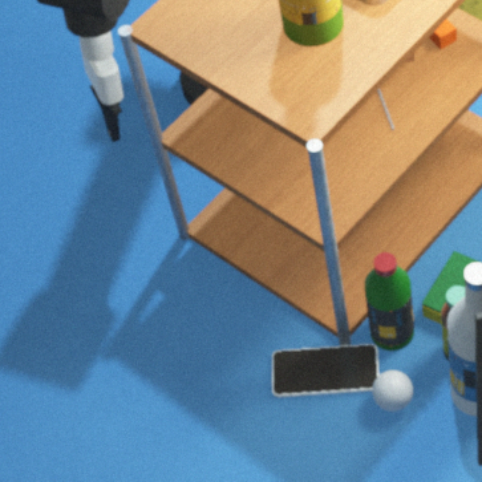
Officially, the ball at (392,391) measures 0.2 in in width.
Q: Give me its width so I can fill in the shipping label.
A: About 0.2 feet, going by the photo. Is 0.2 in a typo?
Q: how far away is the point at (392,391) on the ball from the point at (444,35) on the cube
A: They're about 1.6 feet apart.
